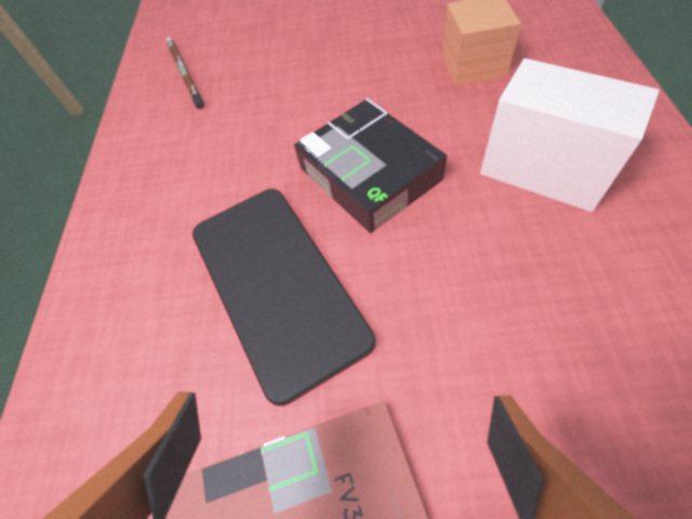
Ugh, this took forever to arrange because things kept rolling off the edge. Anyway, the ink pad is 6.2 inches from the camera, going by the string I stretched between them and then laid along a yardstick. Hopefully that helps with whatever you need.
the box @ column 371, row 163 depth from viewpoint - 12 inches
